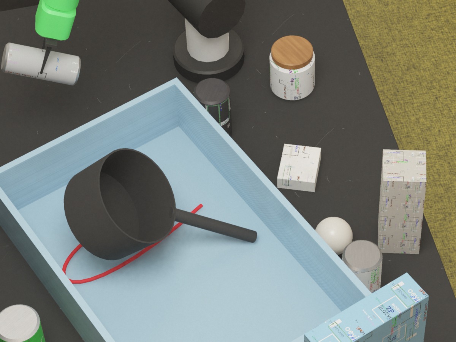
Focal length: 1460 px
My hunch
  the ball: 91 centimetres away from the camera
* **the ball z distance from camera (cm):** 252
